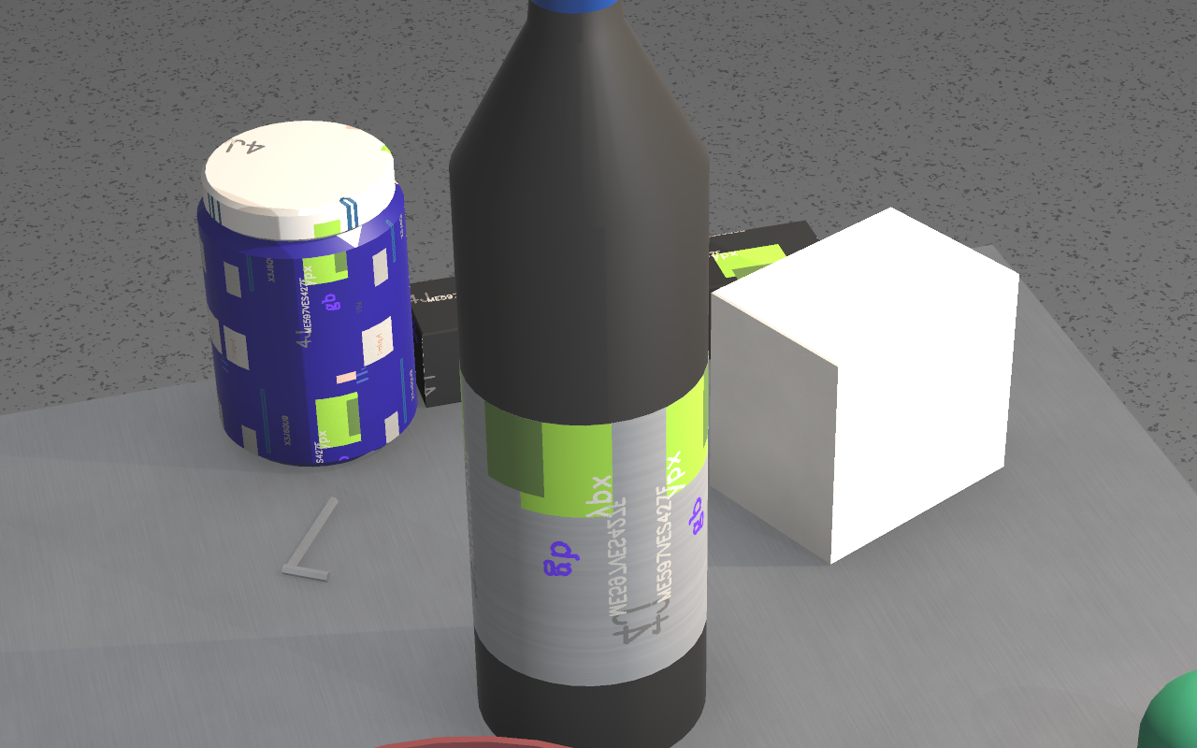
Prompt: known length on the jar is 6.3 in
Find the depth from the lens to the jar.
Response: 47.4 in.

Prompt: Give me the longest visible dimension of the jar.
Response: Based on your figure, 6.3 in.

